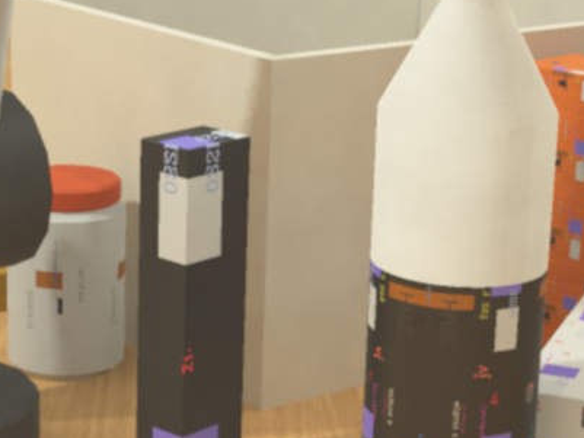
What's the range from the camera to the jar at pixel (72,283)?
About 115 cm
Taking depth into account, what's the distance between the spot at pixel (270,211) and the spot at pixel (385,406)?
About 22.3 cm
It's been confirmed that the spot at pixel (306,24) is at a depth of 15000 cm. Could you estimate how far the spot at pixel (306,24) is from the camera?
Roughly 146.6 cm. The 15000 cm figure must have the wrong number or unit.
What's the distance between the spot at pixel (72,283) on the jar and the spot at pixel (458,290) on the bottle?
About 34.8 cm
